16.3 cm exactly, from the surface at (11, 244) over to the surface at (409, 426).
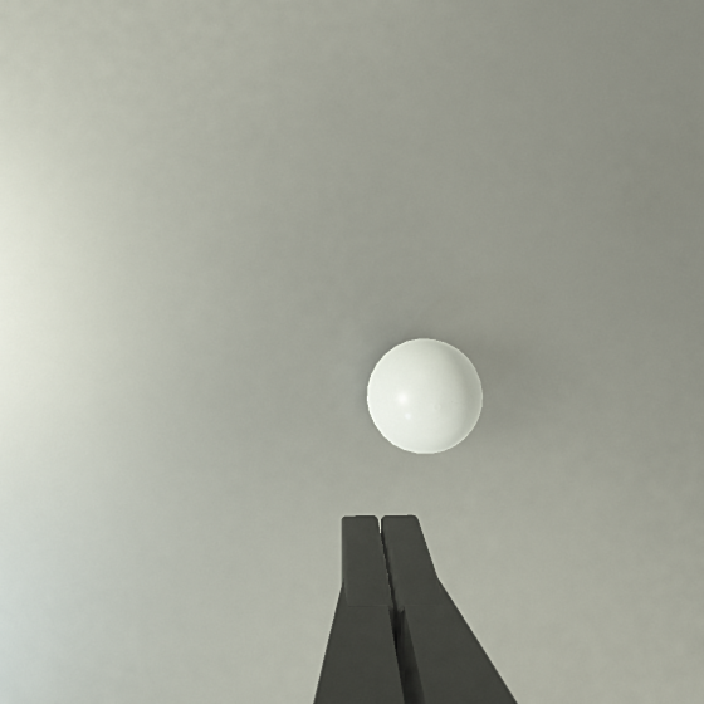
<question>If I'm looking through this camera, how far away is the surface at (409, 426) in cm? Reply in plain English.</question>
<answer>The camera is 22 cm from the surface at (409, 426).</answer>
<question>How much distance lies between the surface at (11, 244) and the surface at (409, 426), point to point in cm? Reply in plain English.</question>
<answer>It's 16.3 cm.</answer>
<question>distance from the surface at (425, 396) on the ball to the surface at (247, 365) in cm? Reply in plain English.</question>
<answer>I get 7.6 cm.</answer>
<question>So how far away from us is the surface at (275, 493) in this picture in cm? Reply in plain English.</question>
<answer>25.8 cm.</answer>
